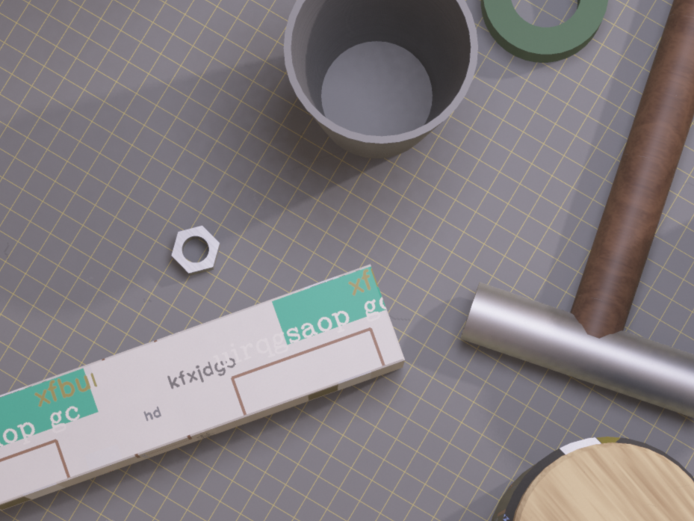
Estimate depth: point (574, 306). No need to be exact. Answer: about 118 cm
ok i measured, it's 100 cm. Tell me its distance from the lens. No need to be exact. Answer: 100 cm
